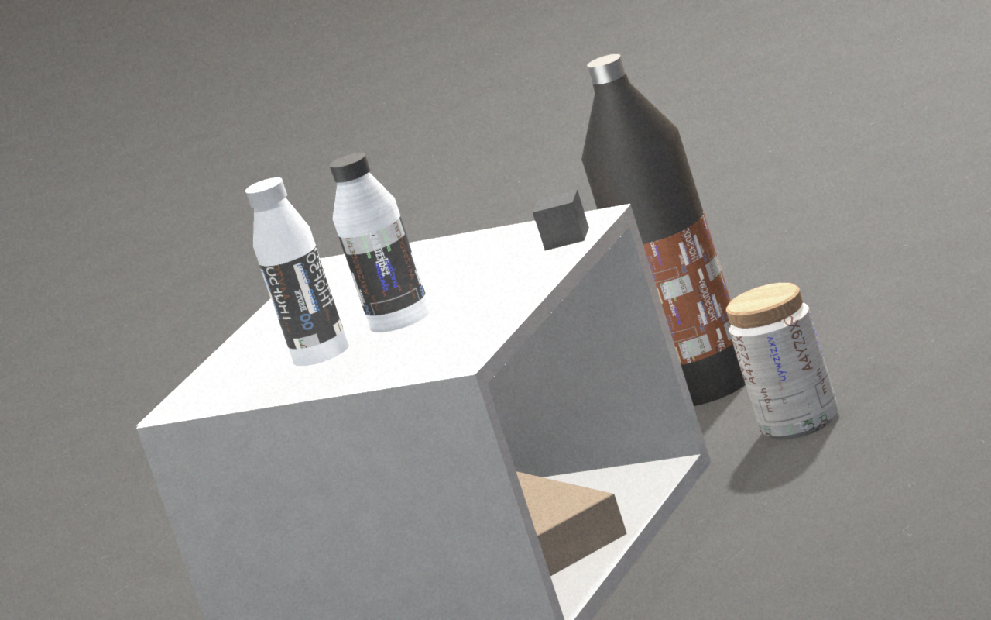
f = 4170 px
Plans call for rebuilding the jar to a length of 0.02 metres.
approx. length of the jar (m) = 0.13
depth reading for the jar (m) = 3.47
